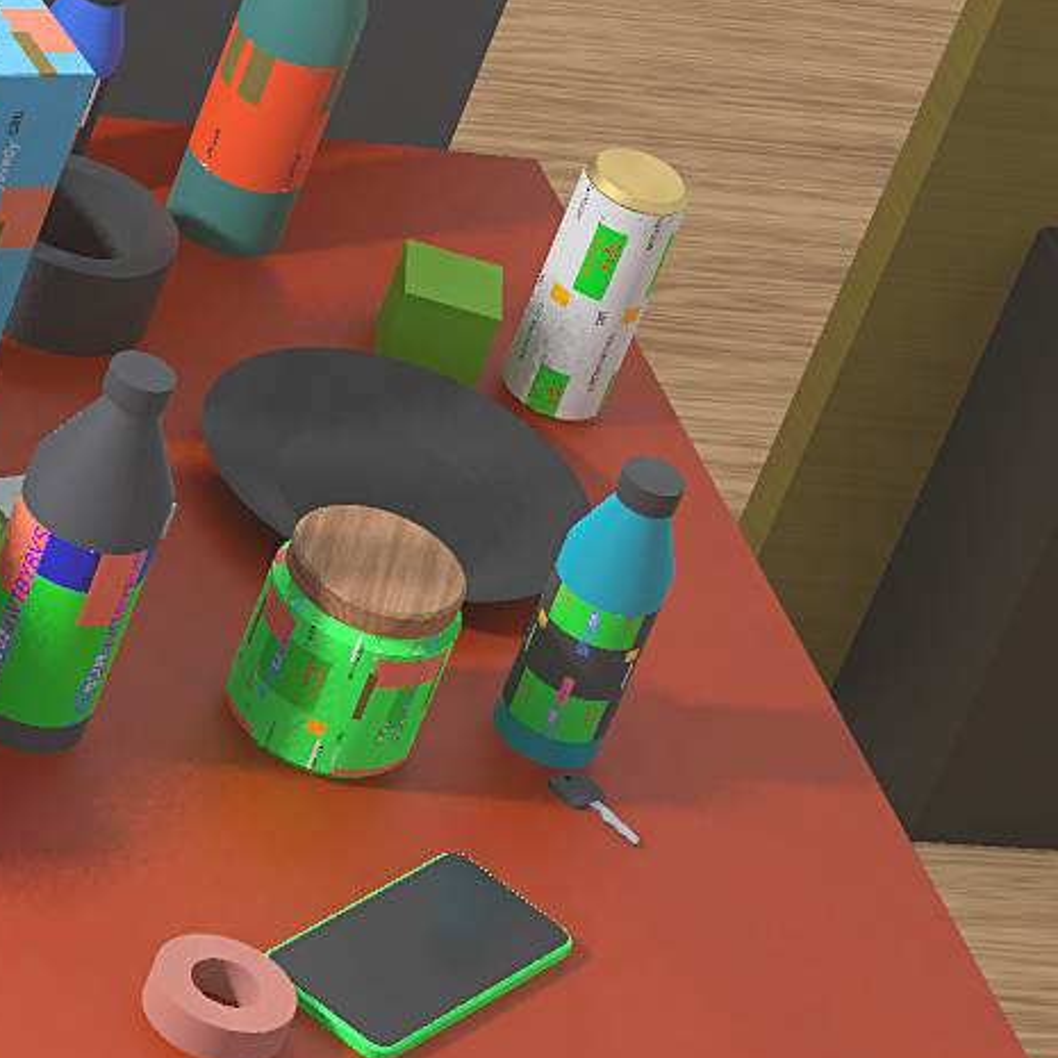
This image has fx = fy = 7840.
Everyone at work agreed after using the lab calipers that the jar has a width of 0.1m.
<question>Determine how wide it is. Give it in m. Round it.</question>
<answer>The answer is 0.1m.</answer>
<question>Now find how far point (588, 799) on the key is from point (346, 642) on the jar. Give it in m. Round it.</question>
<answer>I get 0.2m.</answer>
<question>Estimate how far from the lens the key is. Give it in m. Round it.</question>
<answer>4.1m.</answer>
